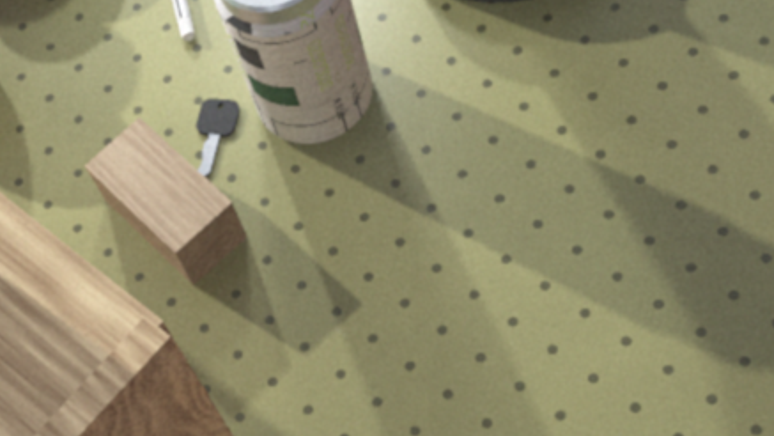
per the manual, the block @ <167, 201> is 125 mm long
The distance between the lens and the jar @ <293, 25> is 1171 mm.
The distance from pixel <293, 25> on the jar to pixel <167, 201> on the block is 172 mm.
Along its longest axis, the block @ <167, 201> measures 125 mm.
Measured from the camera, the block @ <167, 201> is 1264 mm away.
